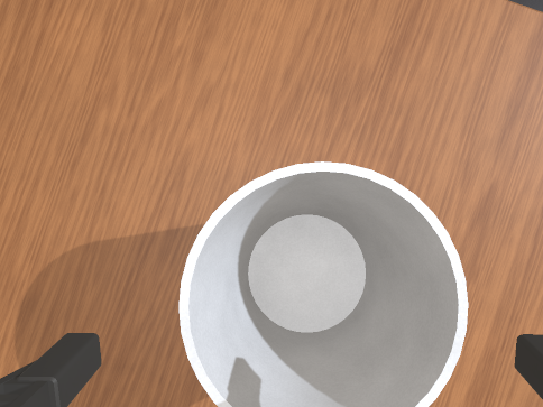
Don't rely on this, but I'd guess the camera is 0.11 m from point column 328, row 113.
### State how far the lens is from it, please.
Around 0.216 m

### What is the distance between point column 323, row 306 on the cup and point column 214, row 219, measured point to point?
Around 0.096 m

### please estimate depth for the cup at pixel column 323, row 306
Around 0.21 m

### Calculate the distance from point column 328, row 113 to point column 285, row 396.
Around 0.13 m

